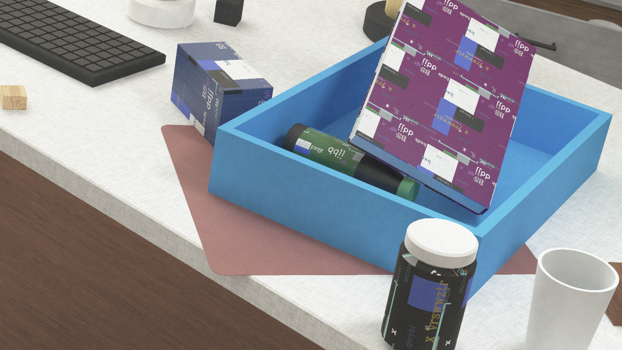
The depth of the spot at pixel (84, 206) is 2.82 m.
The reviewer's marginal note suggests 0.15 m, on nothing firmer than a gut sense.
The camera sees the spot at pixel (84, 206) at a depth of 2.82 m.
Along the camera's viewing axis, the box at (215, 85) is 1.44 m out.
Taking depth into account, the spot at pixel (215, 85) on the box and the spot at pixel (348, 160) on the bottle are 0.18 m apart.
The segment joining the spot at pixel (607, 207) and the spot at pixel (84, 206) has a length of 1.57 m.
